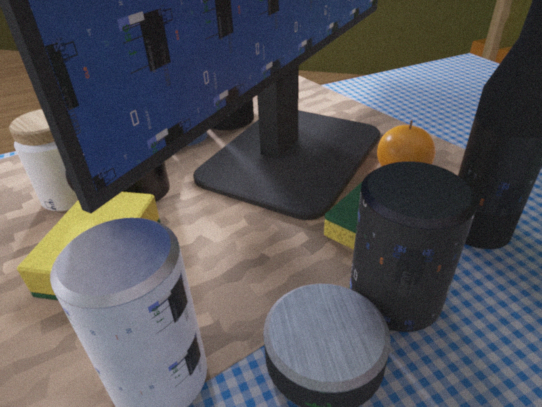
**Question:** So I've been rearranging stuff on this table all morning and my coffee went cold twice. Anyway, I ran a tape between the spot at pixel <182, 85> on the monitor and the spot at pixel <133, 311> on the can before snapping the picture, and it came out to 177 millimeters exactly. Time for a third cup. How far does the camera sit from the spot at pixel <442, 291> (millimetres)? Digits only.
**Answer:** 302

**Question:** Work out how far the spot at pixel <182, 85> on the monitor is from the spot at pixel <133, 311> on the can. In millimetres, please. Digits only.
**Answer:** 177

